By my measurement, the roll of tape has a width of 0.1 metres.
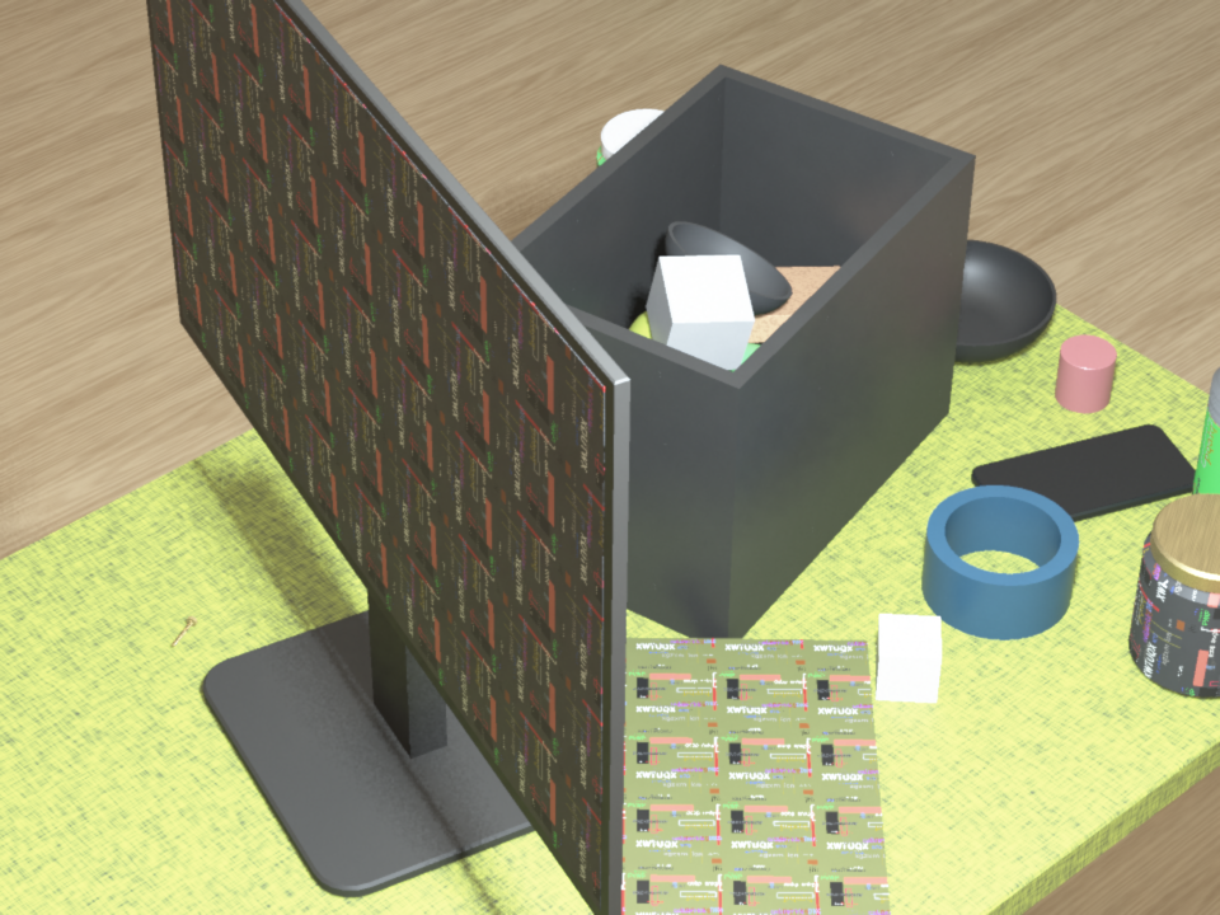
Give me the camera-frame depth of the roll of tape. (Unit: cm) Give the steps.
True size = 10.0 cm (your figure)
Edges: (924, 552), (1074, 573)
Size in the image = √((1074 - 924)² + (573 - 552)²) = 151 px
Focal length ≈ 2990 px
Depth = focal length × true size / size in the image = 2990 × 10.0 / 151 = 198.0 cm
